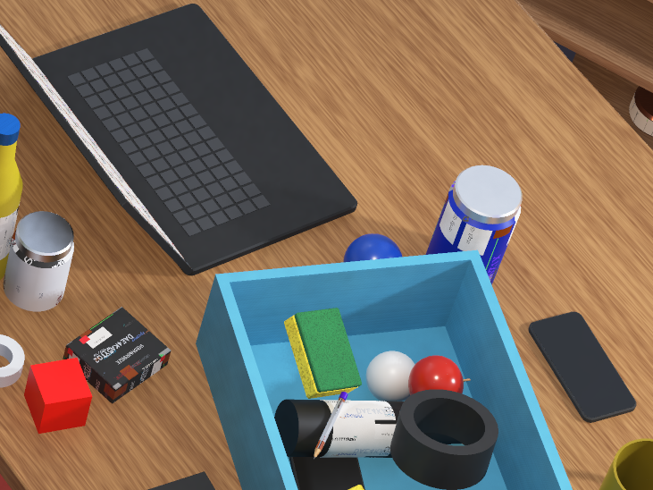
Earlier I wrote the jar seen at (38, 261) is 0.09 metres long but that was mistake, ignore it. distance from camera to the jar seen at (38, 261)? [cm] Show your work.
Actual span ≈ 11.1 cm
Opposite edges: (29, 310), (49, 212)
Span in pixels = √((49 - 29)² + (310 - 212)²) = 100 px
Focal length ≈ 3000 px
Distance from the camera = focal length × actual span / span in pixels = 3000 × 11.1 / 100 = 333.0 cm
